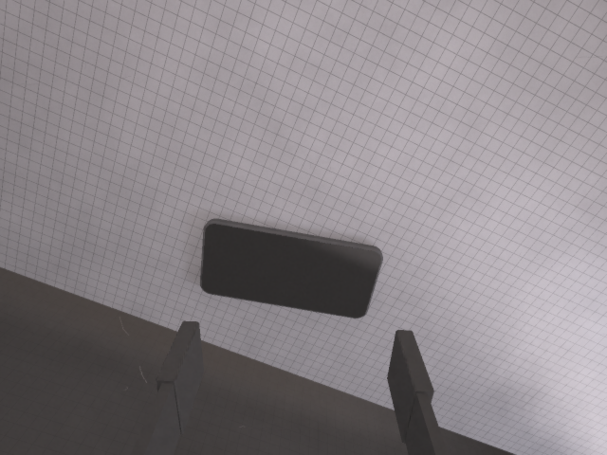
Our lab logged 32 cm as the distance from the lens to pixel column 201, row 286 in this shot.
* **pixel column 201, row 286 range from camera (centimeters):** 32
